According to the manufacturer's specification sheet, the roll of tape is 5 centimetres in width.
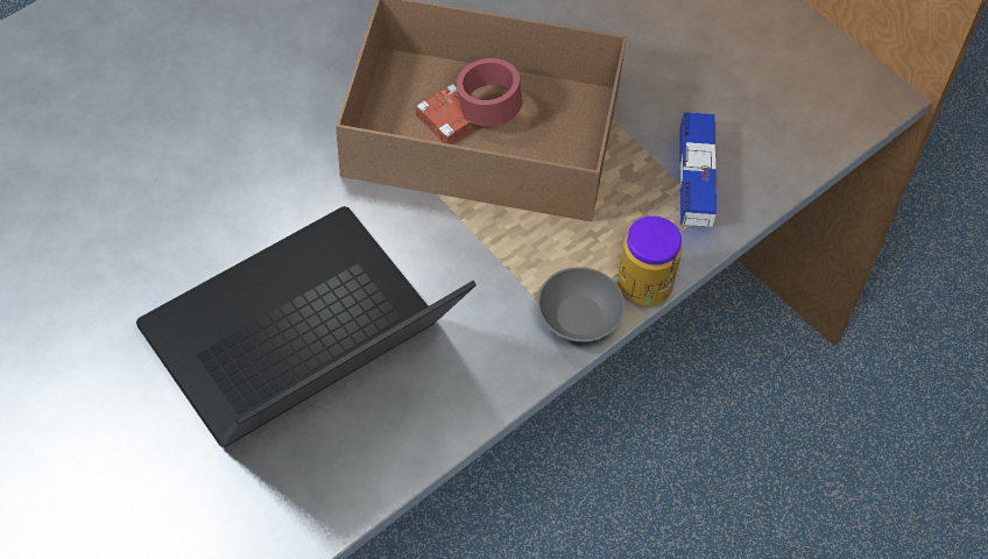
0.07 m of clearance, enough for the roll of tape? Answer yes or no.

Yes.

